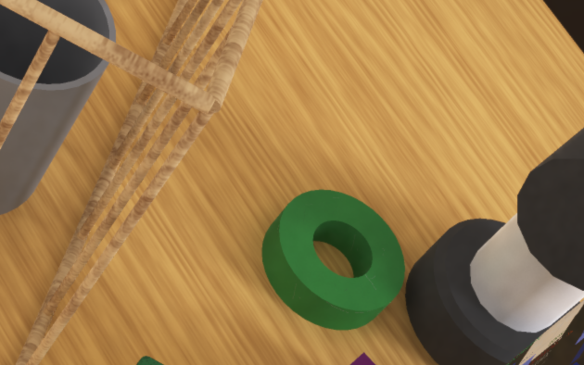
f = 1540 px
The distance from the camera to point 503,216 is 82.7 cm.
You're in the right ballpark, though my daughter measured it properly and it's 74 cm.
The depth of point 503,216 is 74 cm.
